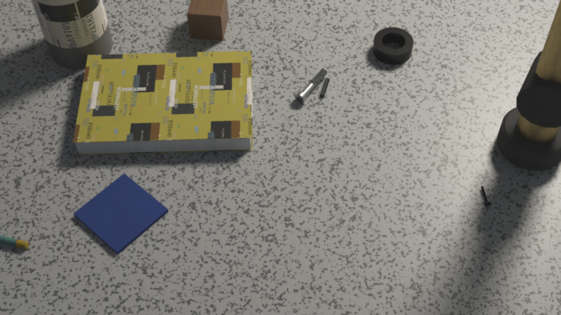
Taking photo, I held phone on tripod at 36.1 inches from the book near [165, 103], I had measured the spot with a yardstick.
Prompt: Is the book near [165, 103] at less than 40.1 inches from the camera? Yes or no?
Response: Yes.

